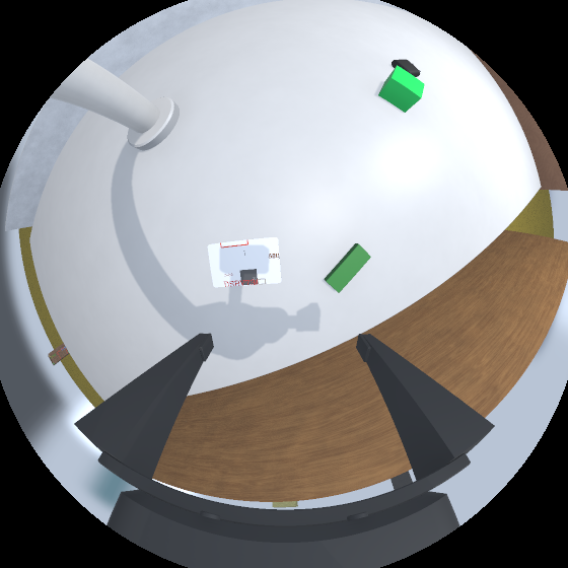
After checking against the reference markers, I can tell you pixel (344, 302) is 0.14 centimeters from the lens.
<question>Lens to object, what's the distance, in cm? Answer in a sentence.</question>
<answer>Roughly 22.7 centimeters. The 0.14 centimeters figure must have the wrong number or unit.</answer>
